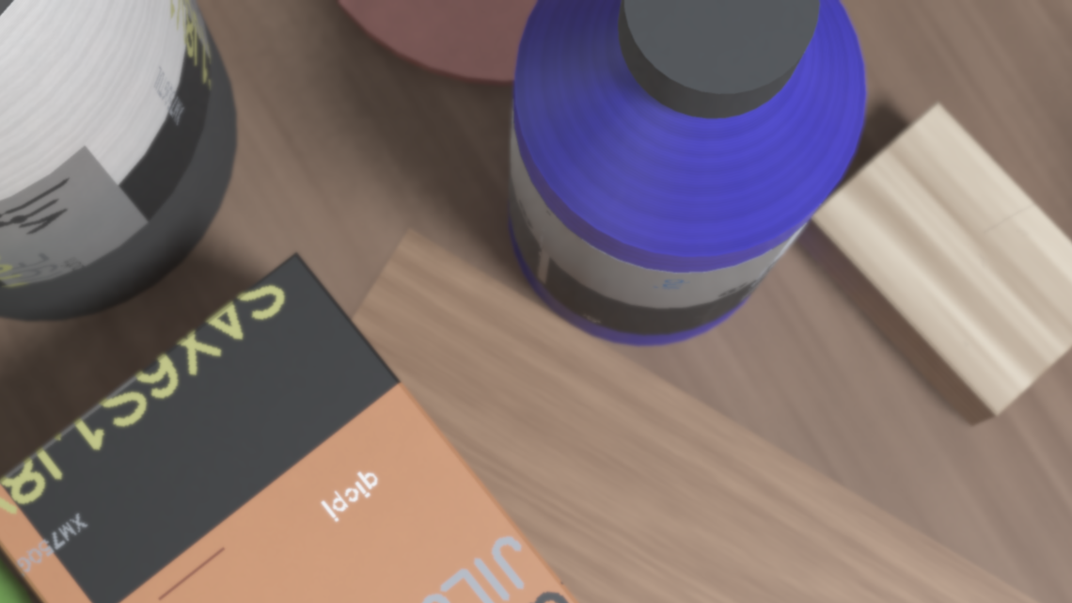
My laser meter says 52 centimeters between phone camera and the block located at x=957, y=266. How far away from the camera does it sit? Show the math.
Distance = 52.0 cm (your figure)
There's nothing to calculate: the depth is 52.0 cm.
